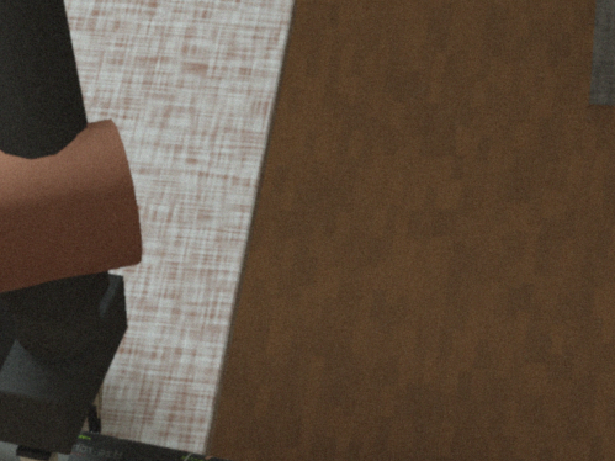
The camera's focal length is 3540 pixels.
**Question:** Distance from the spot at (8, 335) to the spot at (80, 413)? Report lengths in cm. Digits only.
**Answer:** 42

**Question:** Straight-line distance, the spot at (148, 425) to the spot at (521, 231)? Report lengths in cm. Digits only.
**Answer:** 129

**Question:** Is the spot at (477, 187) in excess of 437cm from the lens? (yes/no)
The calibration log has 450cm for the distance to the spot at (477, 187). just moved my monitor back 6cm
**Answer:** Yes.

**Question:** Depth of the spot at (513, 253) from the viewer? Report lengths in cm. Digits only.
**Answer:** 442

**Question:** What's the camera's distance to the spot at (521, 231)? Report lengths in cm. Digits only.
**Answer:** 445

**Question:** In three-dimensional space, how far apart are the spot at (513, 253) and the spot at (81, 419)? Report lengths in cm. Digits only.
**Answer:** 185

